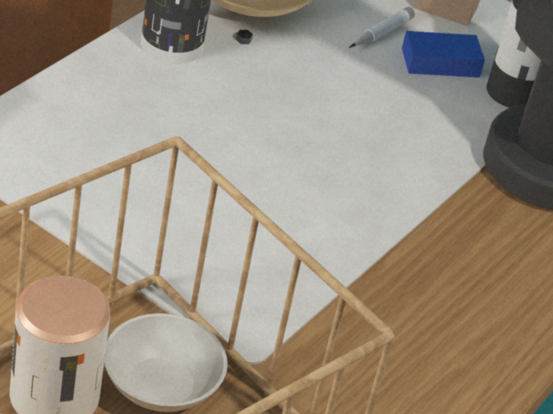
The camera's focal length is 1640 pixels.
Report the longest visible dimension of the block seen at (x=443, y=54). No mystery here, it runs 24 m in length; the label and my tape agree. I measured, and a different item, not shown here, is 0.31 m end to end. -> 24 m can't be right. It looks like about 0.09 m.
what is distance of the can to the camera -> 1.27 m
